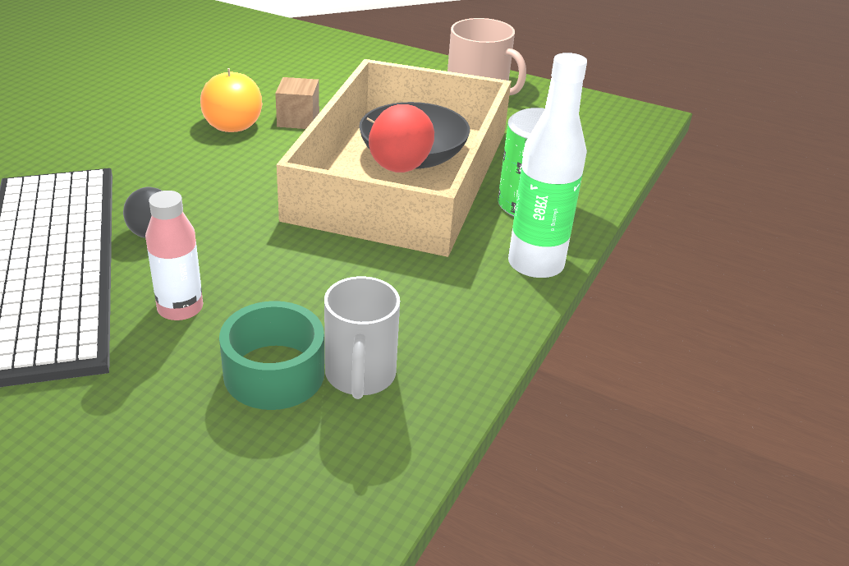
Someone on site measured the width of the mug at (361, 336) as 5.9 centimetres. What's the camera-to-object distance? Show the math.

Real span ≈ 5.9 cm (from the question)
Endpoints: (324, 337), (397, 337)
Span in the image = 397 - 324 = 73 px
Focal length ≈ 880 px
Distance from the camera = focal length · real span / span in the image = 880 · 5.9 / 73 = 71.1 cm
